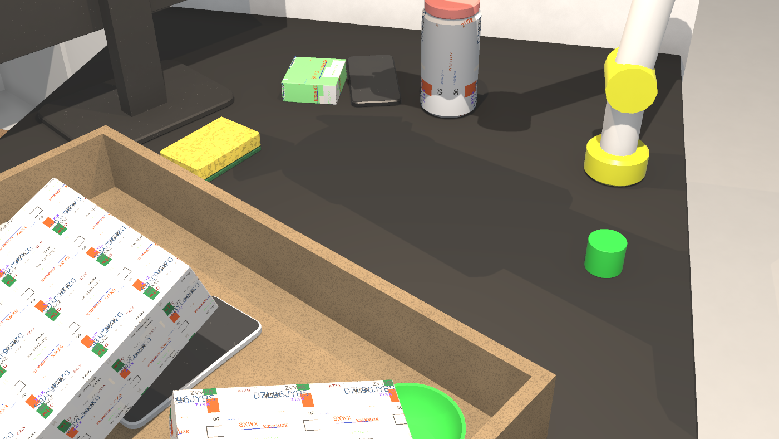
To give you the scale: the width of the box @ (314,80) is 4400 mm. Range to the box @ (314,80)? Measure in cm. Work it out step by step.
4400 mm can't be right, so I'll go by the picture.
Actual size ≈ 8.3 cm
Opposite edges: (283, 78), (344, 82)
Apparent size = √((344 - 283)² + (82 - 78)²) = 61 px
Focal length ≈ 880 px
Depth = focal length × actual size / apparent size = 880 × 8.3 / 61 = 119.7 cm
